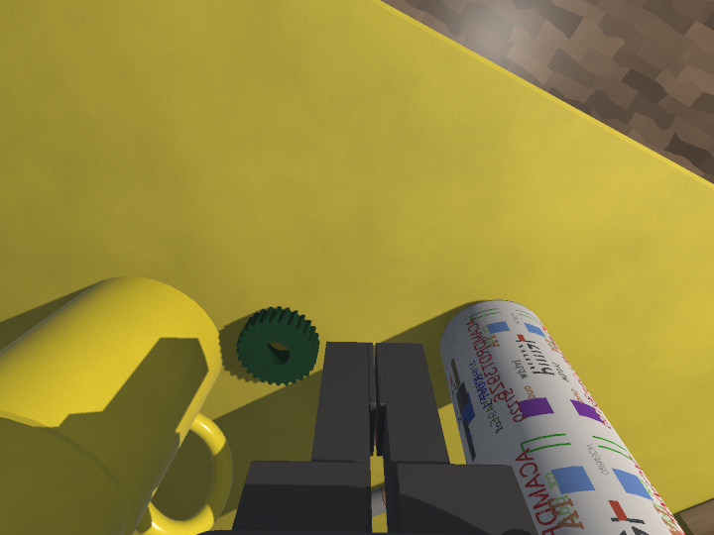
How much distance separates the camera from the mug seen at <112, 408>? 144mm
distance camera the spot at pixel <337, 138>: 173mm
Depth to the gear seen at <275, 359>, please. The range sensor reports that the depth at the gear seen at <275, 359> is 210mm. 210mm
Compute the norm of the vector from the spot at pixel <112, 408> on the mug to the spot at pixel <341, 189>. 121mm
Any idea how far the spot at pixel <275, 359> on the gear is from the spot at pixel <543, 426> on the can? 132mm
